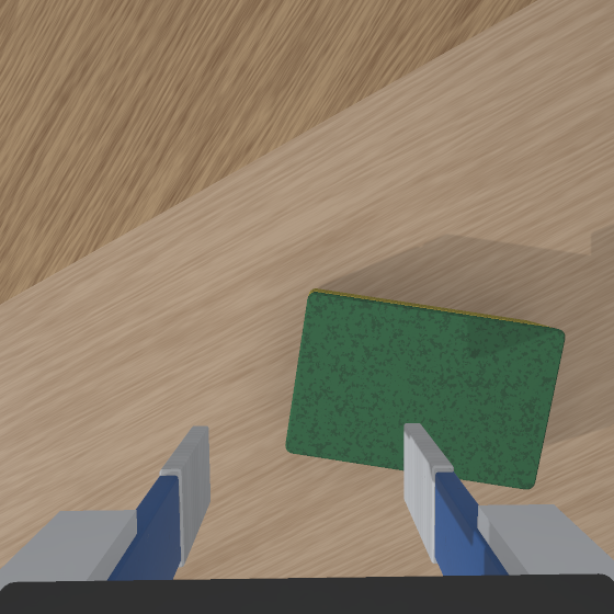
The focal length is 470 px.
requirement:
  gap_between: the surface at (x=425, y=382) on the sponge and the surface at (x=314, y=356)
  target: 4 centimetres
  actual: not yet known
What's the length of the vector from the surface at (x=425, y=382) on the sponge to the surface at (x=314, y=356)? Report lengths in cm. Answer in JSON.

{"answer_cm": 4.9}

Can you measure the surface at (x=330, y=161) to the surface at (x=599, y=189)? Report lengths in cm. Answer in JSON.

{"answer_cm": 12.9}

